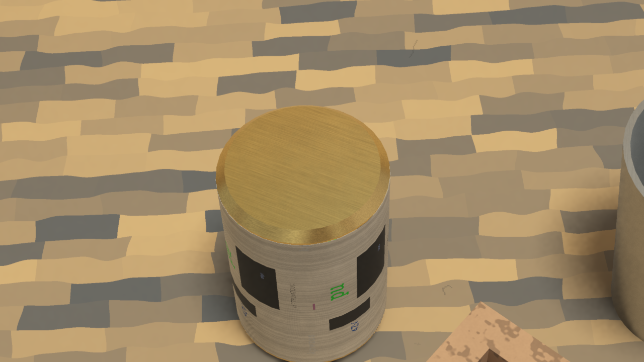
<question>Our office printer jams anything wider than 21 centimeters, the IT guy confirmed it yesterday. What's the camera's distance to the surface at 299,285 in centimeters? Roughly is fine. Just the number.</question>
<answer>50</answer>
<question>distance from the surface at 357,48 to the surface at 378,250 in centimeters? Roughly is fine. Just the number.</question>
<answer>20</answer>
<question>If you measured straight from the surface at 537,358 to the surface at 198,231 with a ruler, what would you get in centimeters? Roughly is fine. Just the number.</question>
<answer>32</answer>
